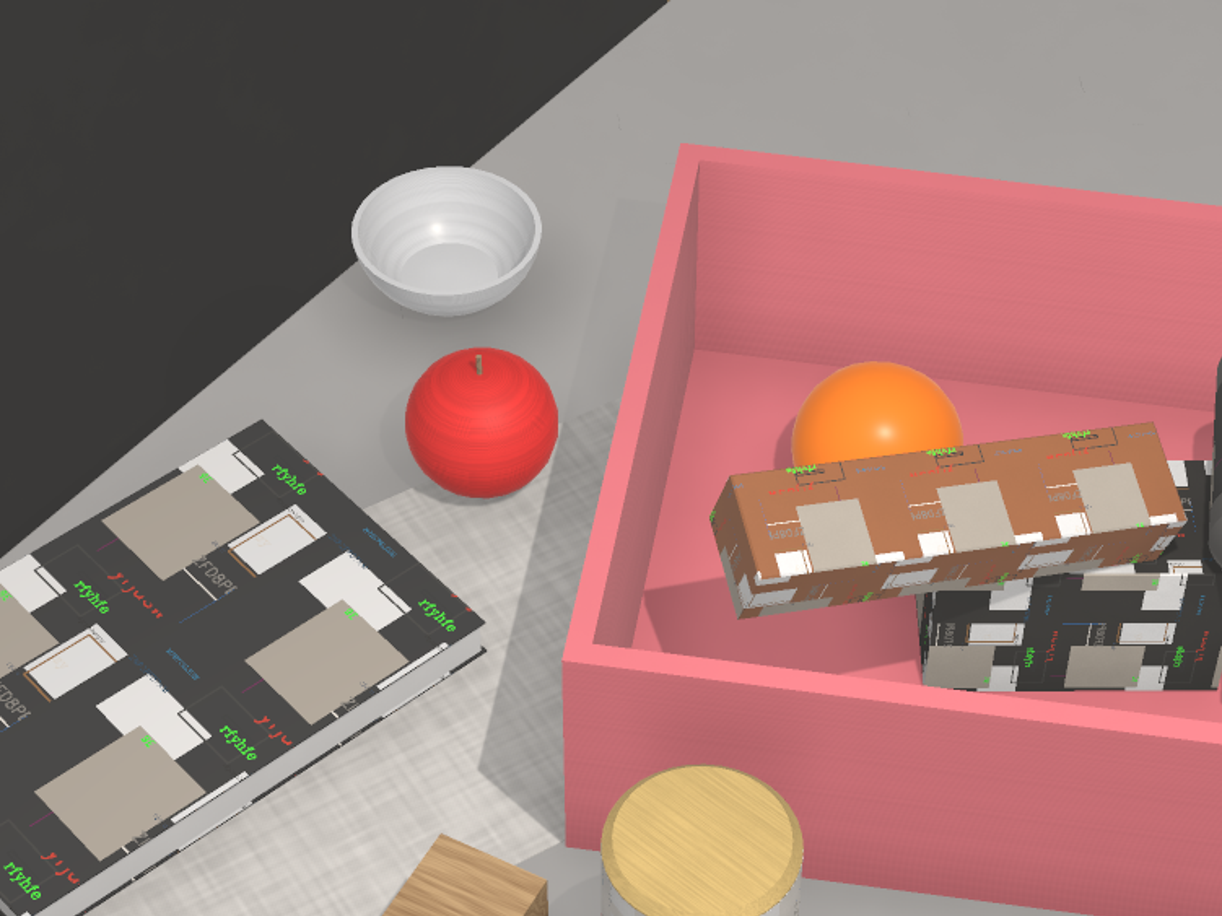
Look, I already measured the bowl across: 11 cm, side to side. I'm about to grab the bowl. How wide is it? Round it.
11 cm
